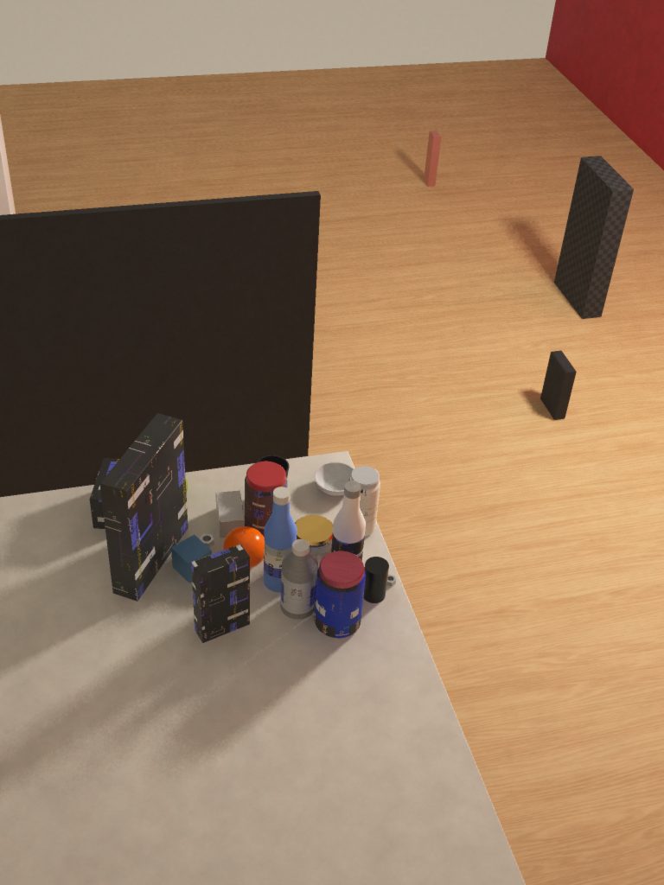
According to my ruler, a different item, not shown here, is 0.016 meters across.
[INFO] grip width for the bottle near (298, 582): 0.06 meters.
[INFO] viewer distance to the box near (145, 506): 1.91 meters.
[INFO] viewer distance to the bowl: 2.28 meters.
